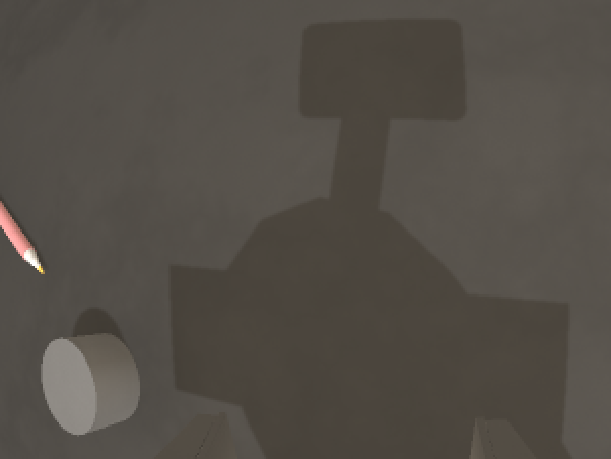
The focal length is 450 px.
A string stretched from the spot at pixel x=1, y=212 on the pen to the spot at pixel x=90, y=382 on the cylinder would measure 13 centimetres.
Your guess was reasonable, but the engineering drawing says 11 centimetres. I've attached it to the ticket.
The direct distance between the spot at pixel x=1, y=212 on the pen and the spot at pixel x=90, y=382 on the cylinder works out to 11 centimetres.
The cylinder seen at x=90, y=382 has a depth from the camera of 12 centimetres.
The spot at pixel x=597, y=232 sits 9 centimetres from the camera.
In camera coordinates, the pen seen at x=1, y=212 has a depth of 18 centimetres.
